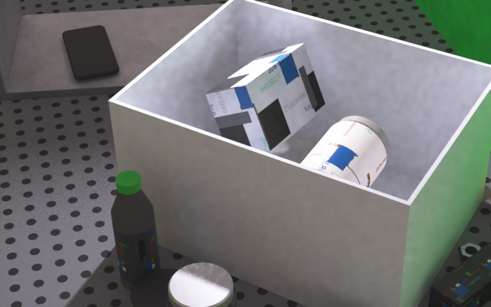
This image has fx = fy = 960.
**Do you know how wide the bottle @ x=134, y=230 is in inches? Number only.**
2

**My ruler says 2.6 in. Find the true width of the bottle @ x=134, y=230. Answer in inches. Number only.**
2.6

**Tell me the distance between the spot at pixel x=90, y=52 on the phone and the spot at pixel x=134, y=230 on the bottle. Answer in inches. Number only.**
28.1

